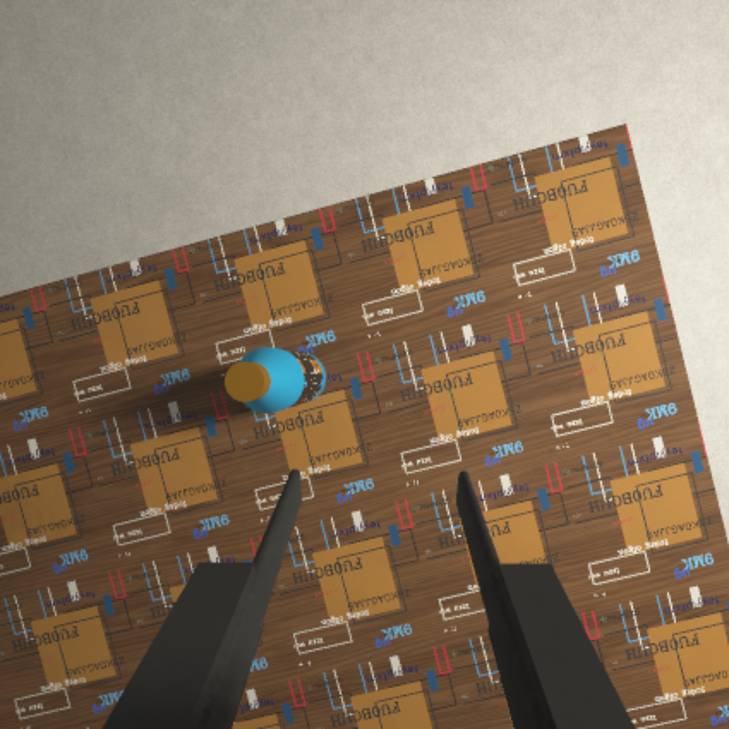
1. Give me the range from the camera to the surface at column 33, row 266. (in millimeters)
1165
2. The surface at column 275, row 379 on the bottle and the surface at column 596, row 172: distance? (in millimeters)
400
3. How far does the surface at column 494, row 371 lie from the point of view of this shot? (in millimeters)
411
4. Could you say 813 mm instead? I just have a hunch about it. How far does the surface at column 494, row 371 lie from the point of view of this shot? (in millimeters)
411
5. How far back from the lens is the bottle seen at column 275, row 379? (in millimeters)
313
